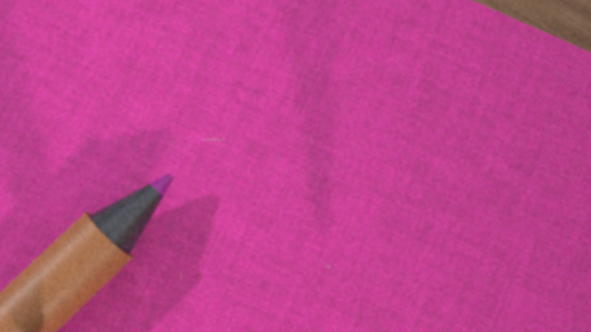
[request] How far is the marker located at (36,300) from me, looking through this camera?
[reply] 15.4 centimetres
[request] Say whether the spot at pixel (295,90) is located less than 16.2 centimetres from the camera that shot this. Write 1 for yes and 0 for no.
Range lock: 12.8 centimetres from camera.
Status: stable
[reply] 1
